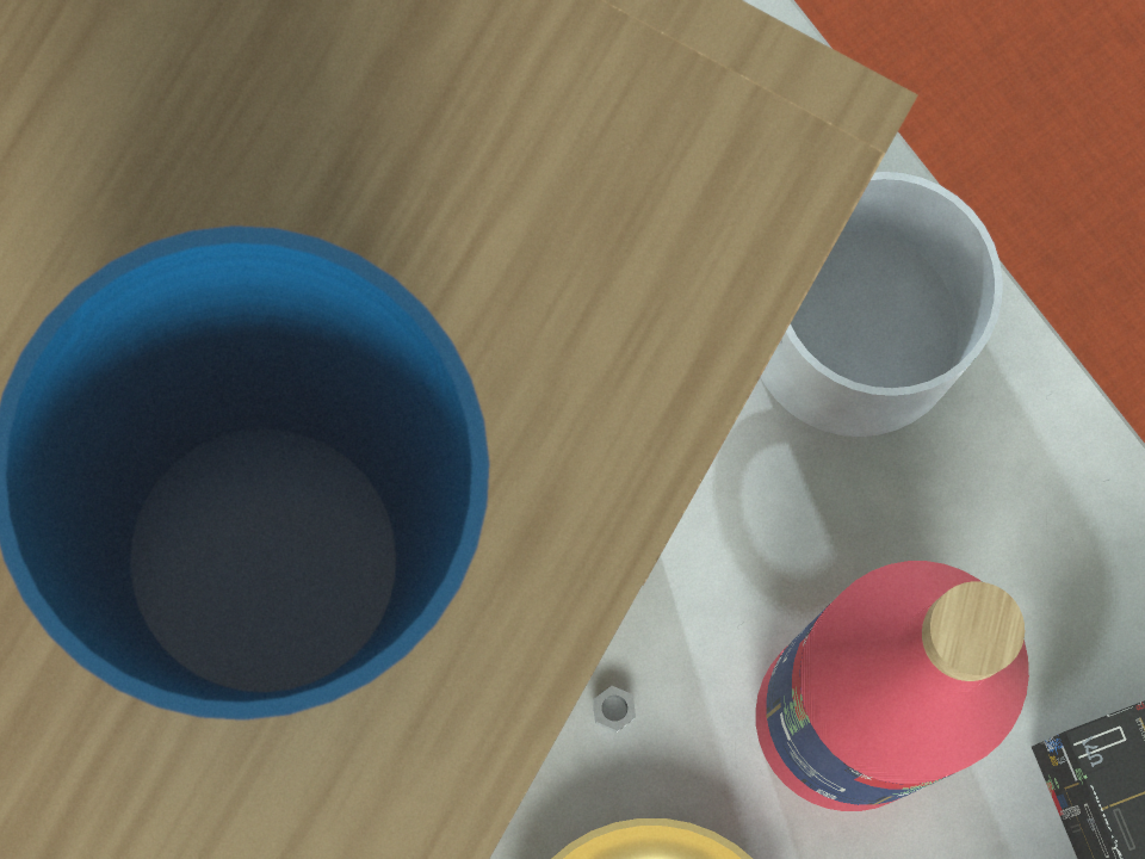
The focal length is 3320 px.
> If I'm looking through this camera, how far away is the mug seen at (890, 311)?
approximately 1375 mm
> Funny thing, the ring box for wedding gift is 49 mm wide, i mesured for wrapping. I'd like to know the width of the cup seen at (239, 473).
approximately 85 mm
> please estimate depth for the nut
approximately 1342 mm
